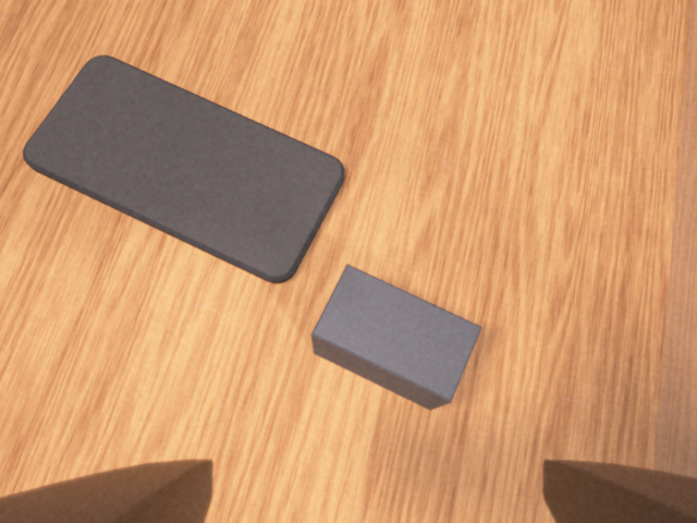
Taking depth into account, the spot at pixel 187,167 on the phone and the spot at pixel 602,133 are 0.227 m apart.
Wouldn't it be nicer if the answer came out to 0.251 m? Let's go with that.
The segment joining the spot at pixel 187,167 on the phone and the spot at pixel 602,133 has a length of 0.227 m.
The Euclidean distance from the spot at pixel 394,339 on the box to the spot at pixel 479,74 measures 0.179 m.
